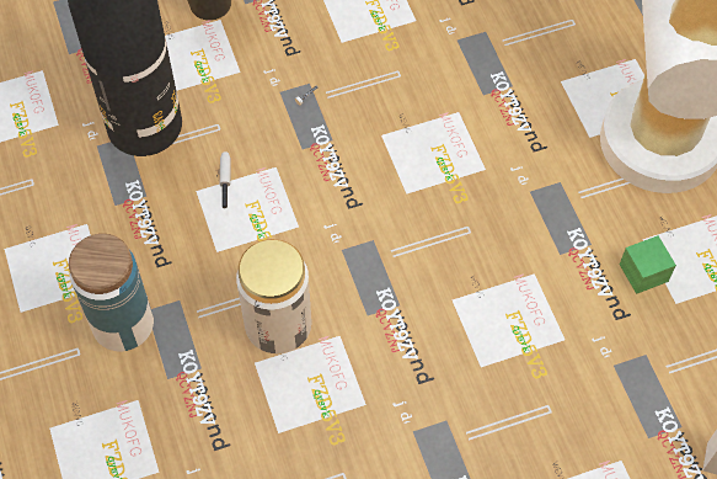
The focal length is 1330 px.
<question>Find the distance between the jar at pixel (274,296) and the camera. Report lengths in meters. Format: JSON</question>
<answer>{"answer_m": 1.27}</answer>
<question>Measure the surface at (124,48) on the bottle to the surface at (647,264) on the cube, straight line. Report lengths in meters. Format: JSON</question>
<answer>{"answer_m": 0.58}</answer>
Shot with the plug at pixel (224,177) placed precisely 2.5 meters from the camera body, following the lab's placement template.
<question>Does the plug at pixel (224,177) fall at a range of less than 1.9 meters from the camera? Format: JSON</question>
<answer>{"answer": false}</answer>
